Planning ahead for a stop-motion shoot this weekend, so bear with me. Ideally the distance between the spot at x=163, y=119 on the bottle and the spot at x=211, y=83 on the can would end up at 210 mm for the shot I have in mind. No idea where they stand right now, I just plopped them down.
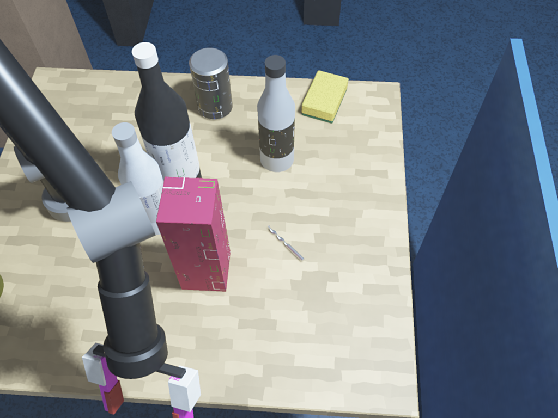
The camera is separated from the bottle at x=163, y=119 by 805 mm.
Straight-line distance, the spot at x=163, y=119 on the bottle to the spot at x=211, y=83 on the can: 201 mm.
